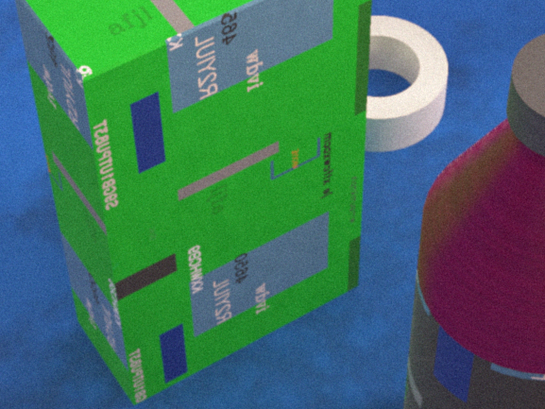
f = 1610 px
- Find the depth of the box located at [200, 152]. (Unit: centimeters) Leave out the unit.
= 46.1
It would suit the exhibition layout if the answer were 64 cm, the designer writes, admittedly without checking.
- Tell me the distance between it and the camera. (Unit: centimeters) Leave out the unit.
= 46.1
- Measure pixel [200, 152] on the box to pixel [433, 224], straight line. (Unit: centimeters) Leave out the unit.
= 8.1
